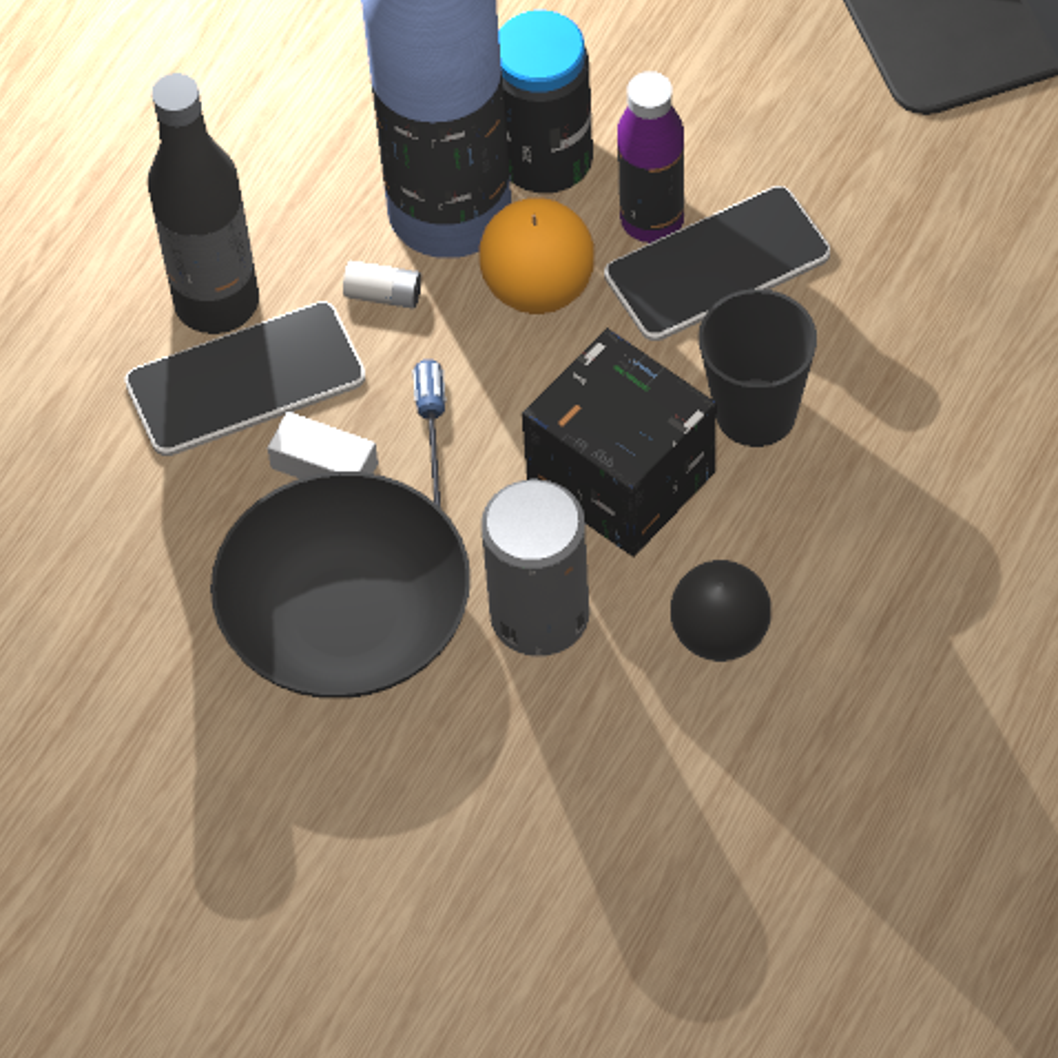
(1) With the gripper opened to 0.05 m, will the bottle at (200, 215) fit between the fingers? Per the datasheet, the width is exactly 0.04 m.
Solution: Yes
